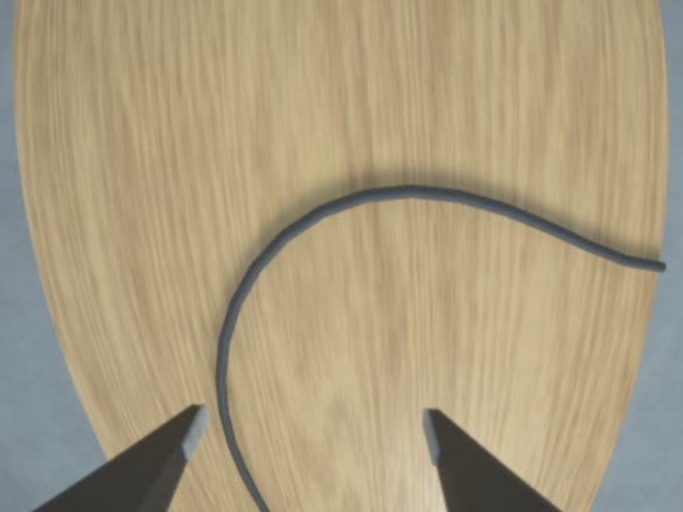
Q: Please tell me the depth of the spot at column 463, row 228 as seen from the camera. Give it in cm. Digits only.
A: 19
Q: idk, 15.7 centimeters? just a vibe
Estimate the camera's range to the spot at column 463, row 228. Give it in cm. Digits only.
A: 19
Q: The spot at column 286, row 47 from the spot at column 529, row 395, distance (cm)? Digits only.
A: 22.7
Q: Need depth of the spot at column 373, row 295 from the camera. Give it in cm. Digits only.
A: 20.1
